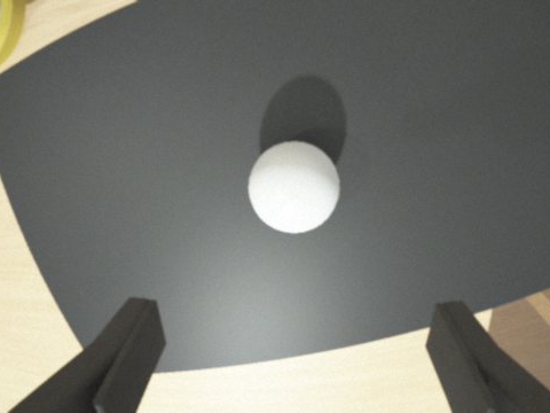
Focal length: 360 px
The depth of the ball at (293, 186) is 20 cm.
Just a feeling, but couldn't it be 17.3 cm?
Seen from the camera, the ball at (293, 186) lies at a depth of 20 cm.
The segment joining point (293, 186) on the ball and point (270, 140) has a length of 6 cm.
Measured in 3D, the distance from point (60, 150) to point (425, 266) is 31.1 cm.
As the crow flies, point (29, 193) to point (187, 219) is 15.3 cm.
